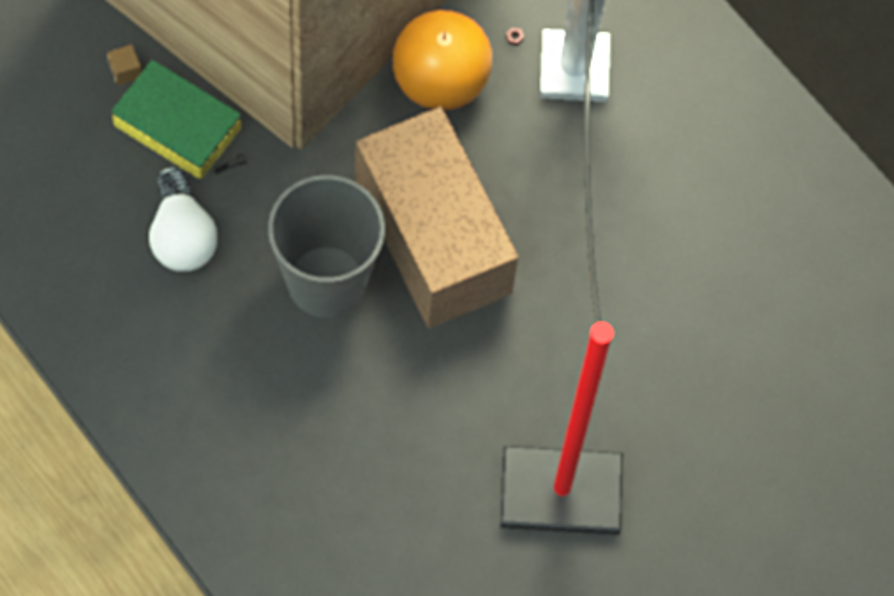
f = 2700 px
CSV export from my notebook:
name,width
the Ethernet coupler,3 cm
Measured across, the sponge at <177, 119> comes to 7 cm.
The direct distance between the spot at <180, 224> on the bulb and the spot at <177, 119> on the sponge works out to 11 cm.
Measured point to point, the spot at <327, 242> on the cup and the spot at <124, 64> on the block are 23 cm apart.
